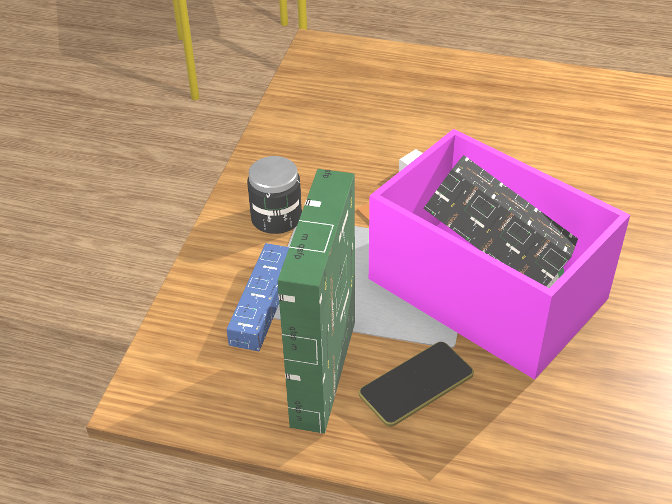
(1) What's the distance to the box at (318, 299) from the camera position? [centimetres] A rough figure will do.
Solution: 112 centimeters
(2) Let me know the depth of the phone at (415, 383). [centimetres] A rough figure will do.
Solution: 136 centimeters
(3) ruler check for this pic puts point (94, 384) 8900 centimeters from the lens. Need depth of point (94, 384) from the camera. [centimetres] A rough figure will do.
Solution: Roughly 247 centimeters. The 8900 centimeters figure must have the wrong number or unit.
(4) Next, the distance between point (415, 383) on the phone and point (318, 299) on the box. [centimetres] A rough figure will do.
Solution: 30 centimeters
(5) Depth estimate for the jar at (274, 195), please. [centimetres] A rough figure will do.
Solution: 152 centimeters
